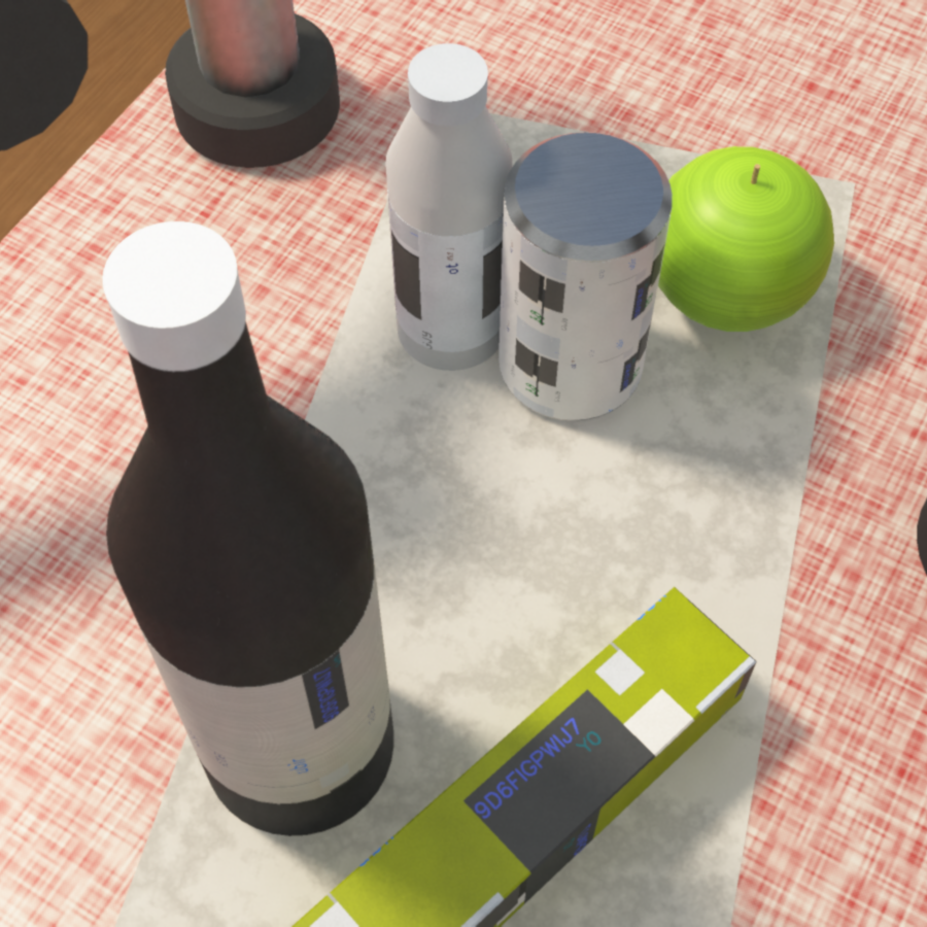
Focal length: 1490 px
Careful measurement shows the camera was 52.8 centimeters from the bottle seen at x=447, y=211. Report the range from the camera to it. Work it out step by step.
Depth ≈ 52.8 cm, as given
No estimate is needed, so the answer is 52.8 cm.
